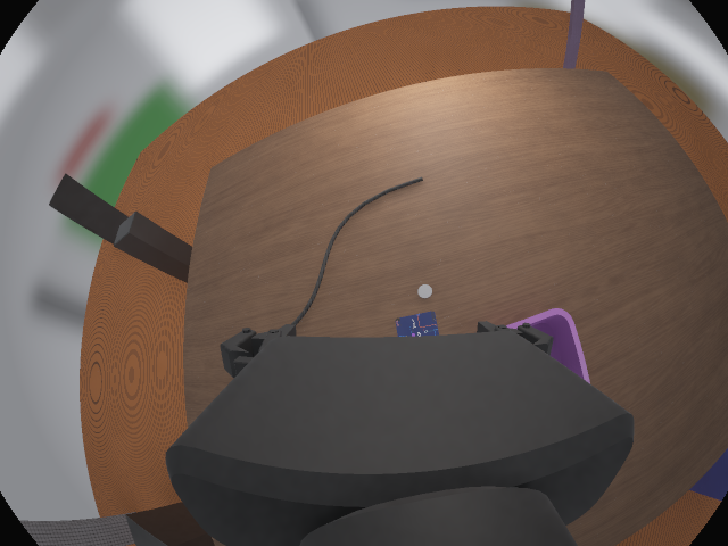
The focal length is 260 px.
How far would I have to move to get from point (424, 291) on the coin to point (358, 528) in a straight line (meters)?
0.34
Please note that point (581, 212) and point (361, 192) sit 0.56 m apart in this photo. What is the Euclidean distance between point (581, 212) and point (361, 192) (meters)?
0.56
